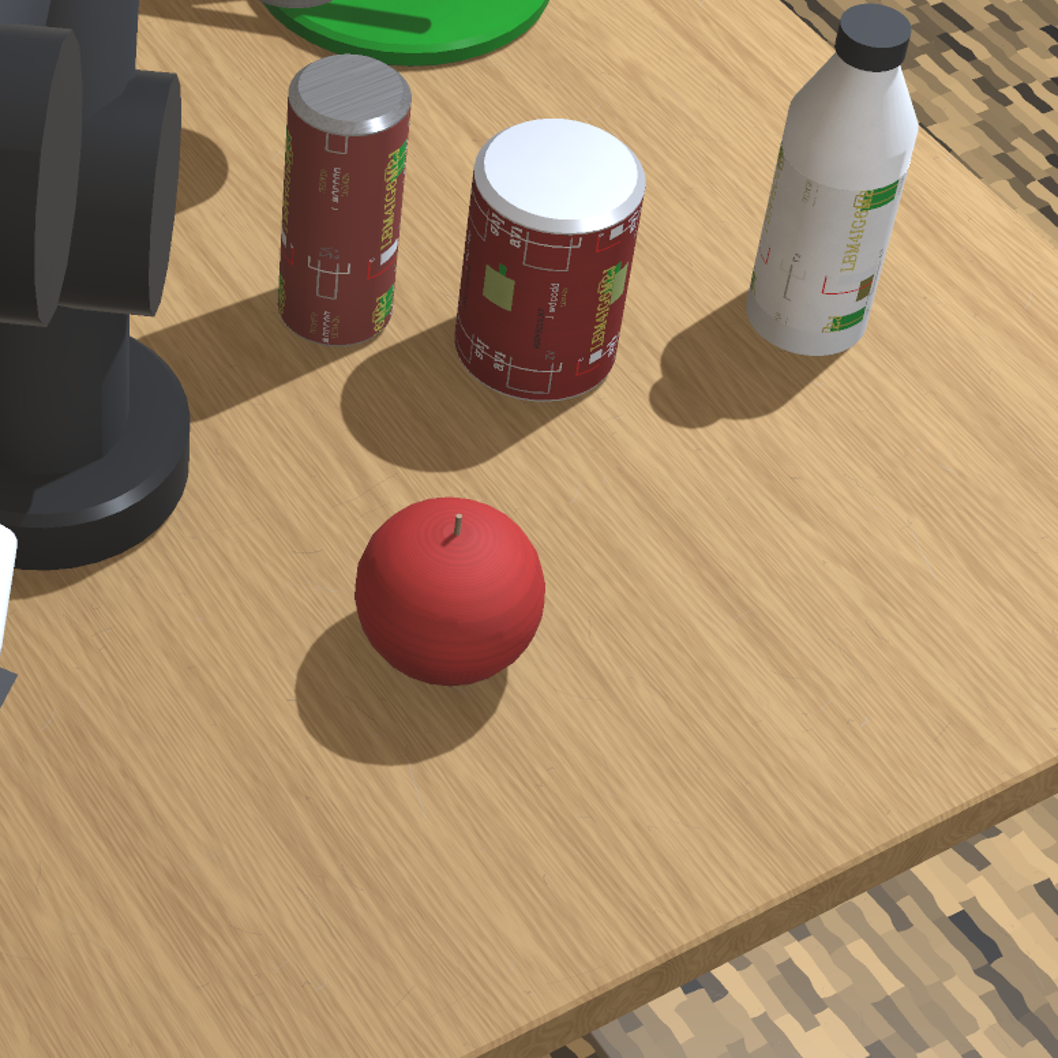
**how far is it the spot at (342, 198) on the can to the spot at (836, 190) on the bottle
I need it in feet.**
0.7 feet.

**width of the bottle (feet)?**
0.2 feet.

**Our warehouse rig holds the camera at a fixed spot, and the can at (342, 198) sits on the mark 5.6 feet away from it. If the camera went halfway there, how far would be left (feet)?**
2.8 feet.

